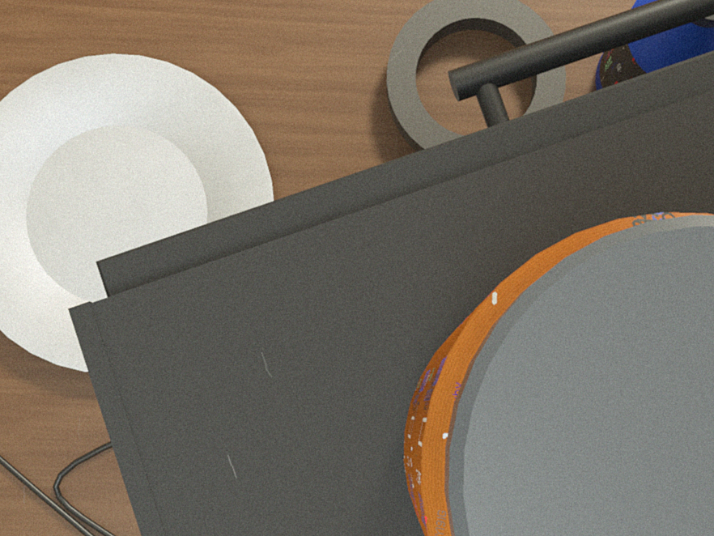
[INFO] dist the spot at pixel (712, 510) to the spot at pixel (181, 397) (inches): 7
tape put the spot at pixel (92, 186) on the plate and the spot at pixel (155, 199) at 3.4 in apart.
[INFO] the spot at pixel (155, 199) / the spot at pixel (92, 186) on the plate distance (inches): 3.4
